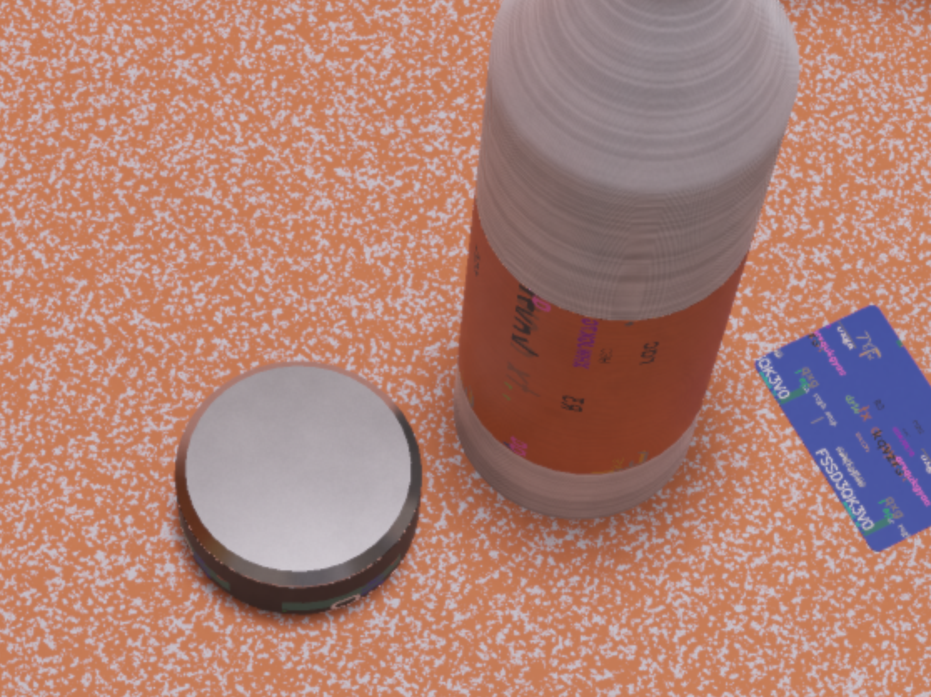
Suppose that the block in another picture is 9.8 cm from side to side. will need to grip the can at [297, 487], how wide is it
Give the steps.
Distance ~ 90.7 cm
Edges: (176, 487), (421, 487)
Size in the image = 421 - 176 = 245 px
Focal length ~ 2660 px
Actual size = distance * size in the image / focal length = 90.7 * 245 / 2660 = 8.4 cm
